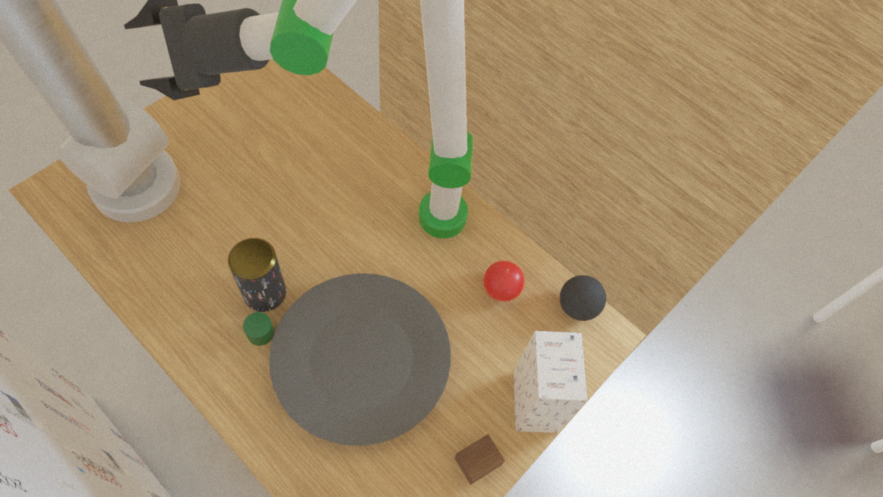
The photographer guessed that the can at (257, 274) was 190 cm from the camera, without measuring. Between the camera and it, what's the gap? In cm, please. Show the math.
True size ≈ 6.3 cm
Edges: (237, 283), (278, 265)
Apparent size = √((278 − 237)² + (283 − 265)²) = 45 px
Focal length ≈ 660 px
Depth = focal length × true size ÷ apparent size = 660 × 6.3 ÷ 45 = 92.4 cm
